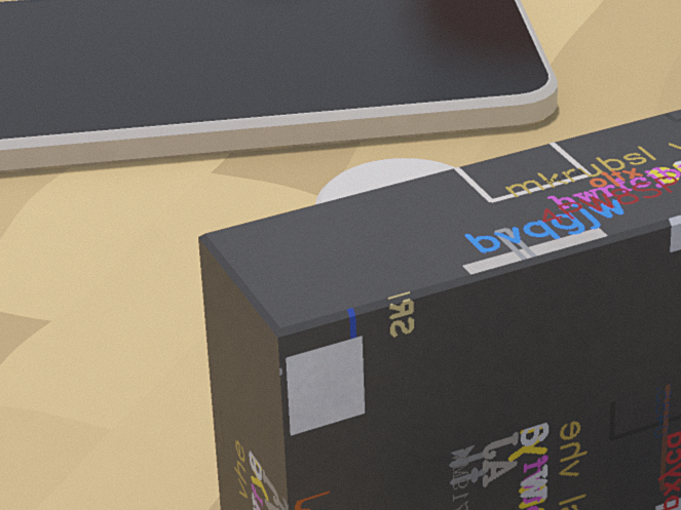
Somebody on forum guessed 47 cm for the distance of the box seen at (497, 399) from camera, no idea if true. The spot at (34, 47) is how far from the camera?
Approximately 49 cm.

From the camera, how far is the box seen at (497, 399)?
Approximately 30 cm.

